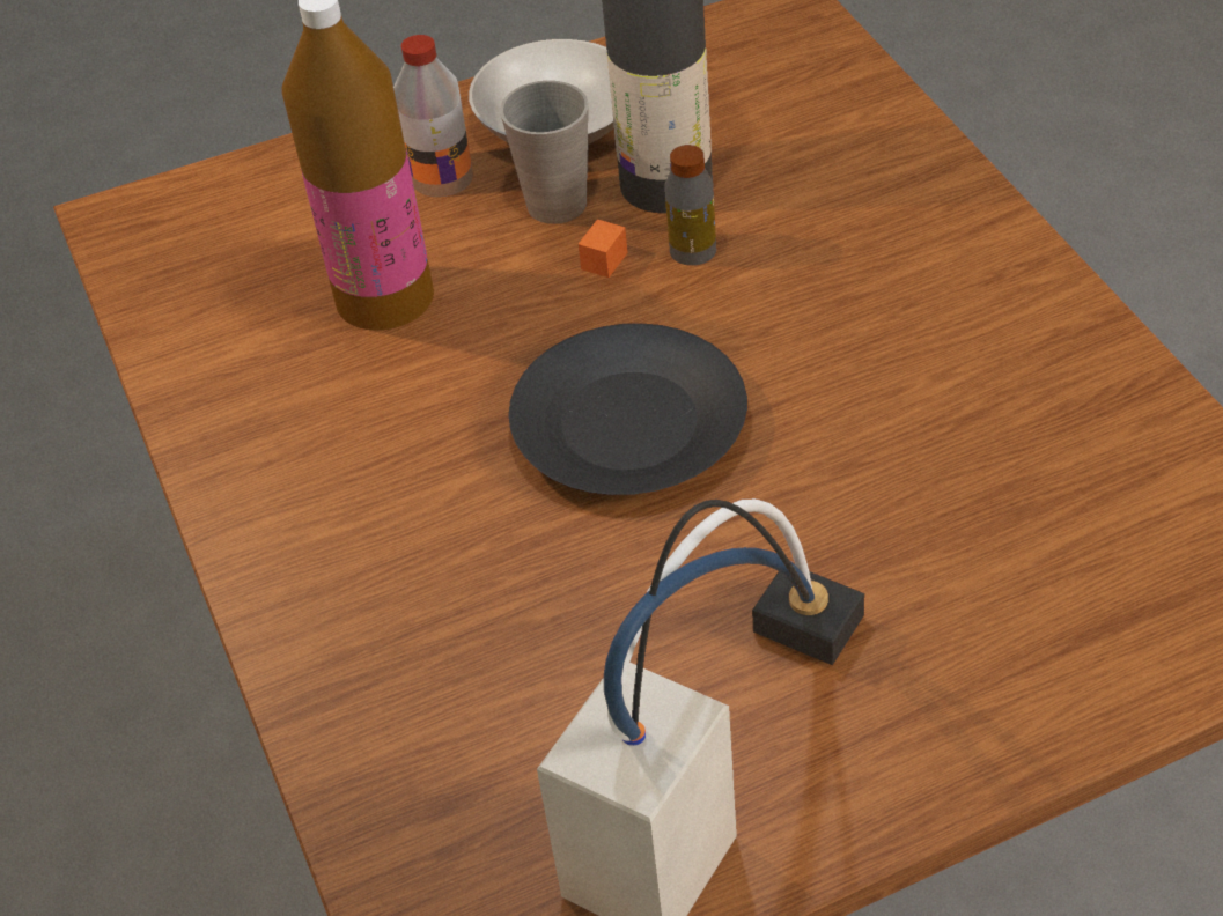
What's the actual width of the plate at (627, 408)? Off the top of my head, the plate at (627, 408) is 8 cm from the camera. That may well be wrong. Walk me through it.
Distance from the camera ≈ 157.3 cm
Edges: (509, 418), (746, 399)
Apparent span = √((746 - 509)² + (418 - 399)²) = 238 px
Focal length ≈ 1900 px
Actual span = distance from the camera × apparent span / focal length = 157.3 × 238 / 1900 = 19.7 cm
